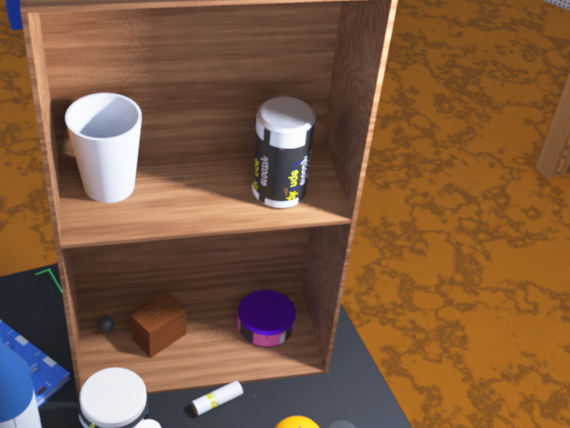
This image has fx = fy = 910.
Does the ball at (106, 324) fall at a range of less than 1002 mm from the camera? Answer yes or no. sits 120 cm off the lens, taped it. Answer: No
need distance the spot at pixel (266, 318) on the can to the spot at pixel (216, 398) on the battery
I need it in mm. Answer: Approx. 132 mm
